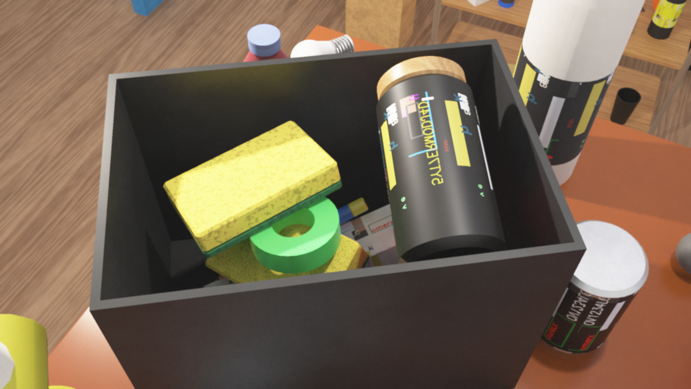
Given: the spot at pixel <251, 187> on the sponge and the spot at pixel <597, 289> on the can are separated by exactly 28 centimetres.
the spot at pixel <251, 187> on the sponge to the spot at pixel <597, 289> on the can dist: 28 centimetres.
